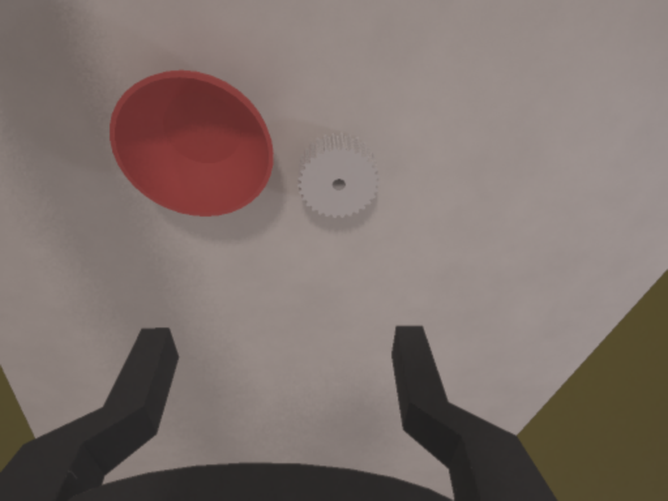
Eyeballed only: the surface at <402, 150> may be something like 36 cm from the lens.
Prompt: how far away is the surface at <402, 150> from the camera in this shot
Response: 31.5 cm

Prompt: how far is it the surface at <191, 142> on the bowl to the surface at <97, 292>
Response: 18 cm

